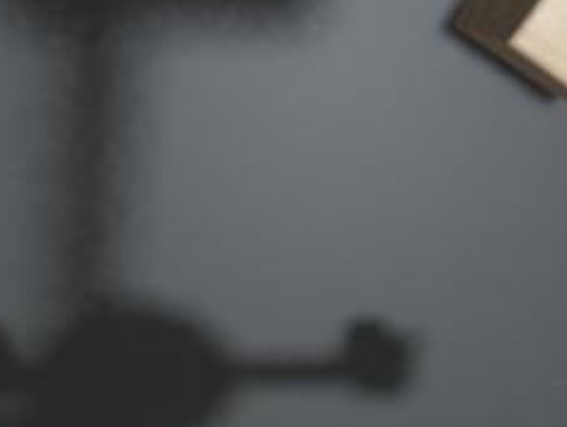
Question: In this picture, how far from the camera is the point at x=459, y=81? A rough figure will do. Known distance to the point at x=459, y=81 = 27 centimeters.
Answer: 27 centimeters

